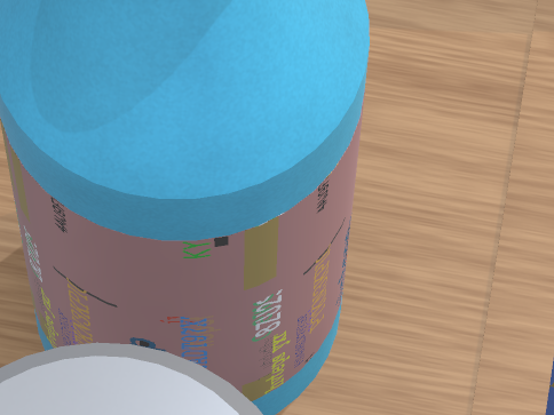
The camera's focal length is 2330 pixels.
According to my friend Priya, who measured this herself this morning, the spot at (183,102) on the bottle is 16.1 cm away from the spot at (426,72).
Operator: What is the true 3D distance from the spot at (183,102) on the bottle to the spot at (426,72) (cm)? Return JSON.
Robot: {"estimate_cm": 16.1}
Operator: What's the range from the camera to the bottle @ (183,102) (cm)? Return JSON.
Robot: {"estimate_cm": 38.5}
